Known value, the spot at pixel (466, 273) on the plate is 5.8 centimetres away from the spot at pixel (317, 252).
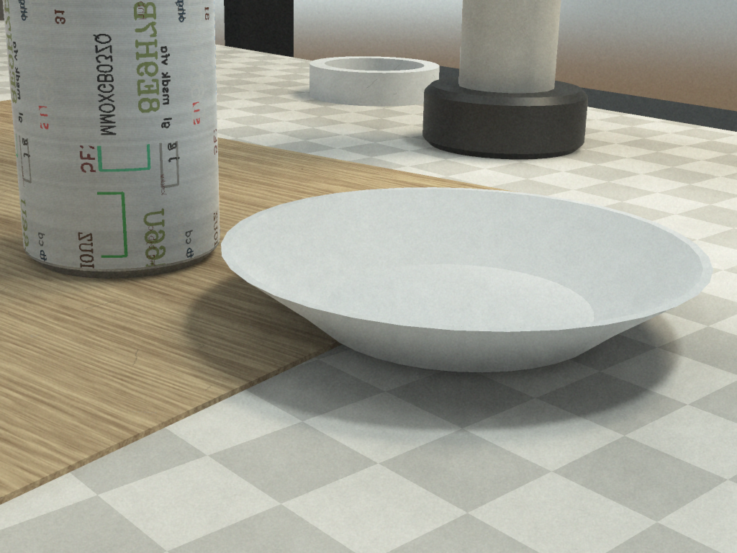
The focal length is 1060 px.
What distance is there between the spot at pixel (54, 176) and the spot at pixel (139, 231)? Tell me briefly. 3.7 centimetres
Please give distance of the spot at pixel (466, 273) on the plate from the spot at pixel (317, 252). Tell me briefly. According to the information above, 5.8 centimetres.
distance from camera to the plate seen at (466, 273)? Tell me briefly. 41 centimetres from the camera.
